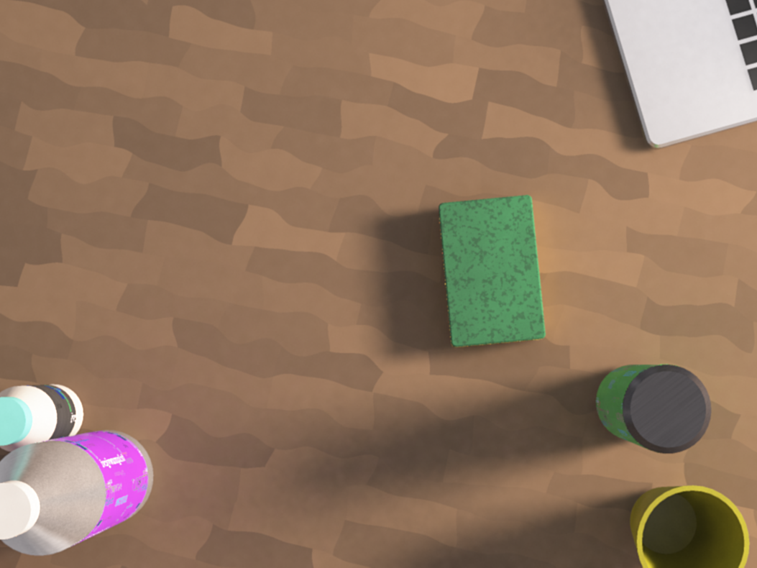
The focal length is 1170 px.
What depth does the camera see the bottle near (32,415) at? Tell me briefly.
The bottle near (32,415) sits about 74.8 centimetres away.

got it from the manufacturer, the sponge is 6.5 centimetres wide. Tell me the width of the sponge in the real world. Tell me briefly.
6.5 centimetres

